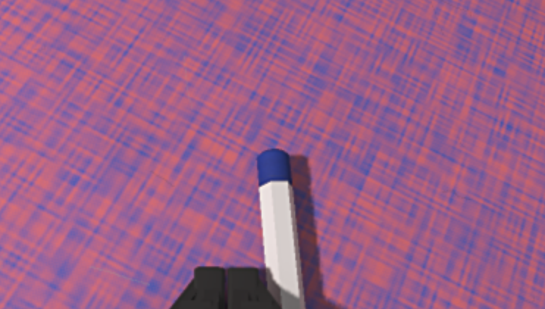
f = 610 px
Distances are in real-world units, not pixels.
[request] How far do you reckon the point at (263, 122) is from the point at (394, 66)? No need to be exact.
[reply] 5 centimetres
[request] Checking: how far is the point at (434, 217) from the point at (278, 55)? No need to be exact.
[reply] 7 centimetres
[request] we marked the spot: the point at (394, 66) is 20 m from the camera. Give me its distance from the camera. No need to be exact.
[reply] It looks closer to 20 centimetres, so I'd double-check that 20 m.
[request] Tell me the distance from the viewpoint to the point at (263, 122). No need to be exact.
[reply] 18 centimetres
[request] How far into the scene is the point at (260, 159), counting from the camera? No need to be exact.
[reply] 17 centimetres
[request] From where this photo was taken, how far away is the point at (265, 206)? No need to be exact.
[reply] 16 centimetres
